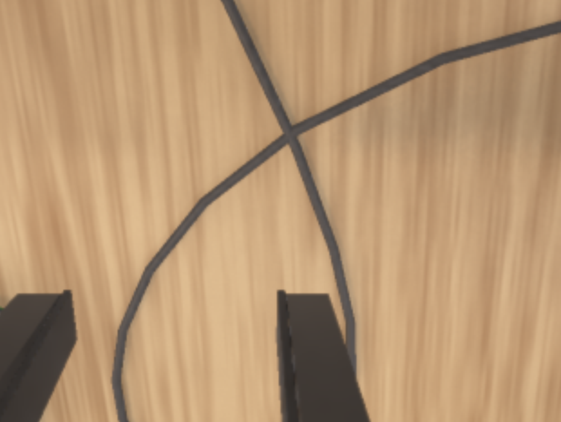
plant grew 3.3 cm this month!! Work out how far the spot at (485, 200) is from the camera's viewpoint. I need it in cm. About 17.7 cm.
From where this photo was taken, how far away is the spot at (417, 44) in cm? About 16.1 cm.
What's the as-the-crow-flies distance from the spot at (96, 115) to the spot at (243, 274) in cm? About 6.5 cm.
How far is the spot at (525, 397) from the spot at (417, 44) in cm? About 12.2 cm.
